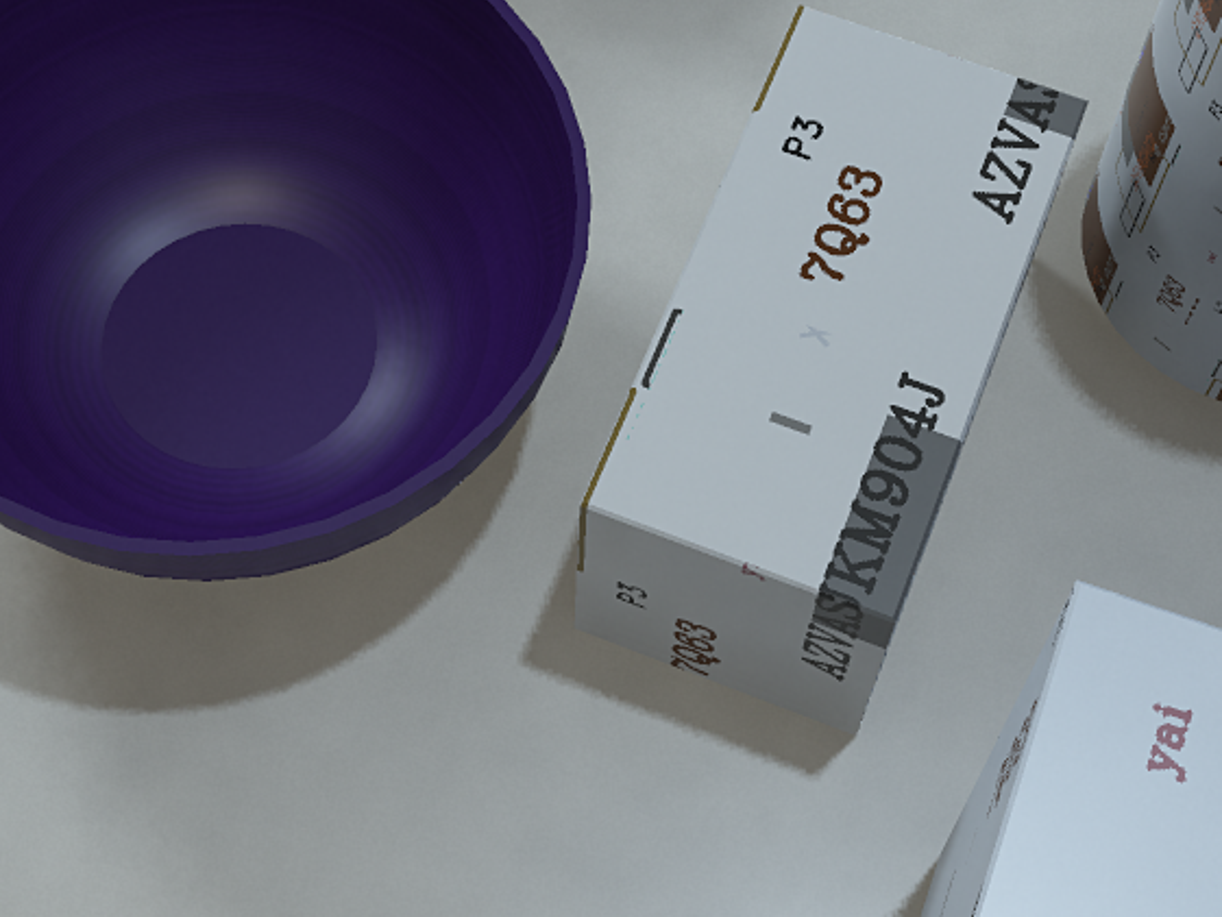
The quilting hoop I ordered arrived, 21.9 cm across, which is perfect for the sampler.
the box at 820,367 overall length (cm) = 14.6
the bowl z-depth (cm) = 62.7
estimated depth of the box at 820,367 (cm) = 53.8
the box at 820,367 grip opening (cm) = 6.7
